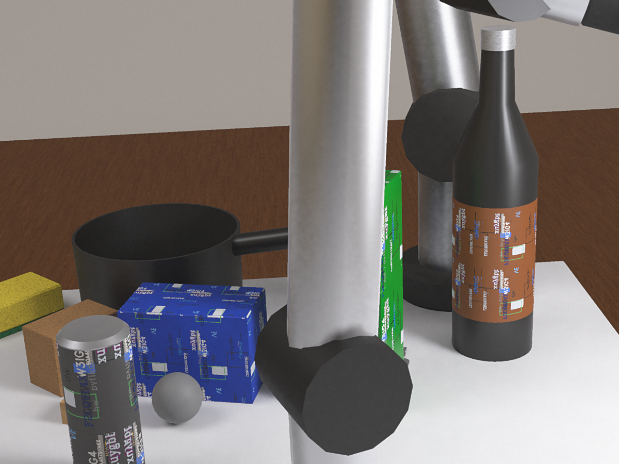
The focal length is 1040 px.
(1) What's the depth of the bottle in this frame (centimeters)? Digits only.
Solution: 91.6
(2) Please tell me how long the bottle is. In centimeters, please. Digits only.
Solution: 30.5
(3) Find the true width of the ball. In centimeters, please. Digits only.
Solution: 4.2
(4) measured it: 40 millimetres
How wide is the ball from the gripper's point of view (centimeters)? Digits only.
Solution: 4
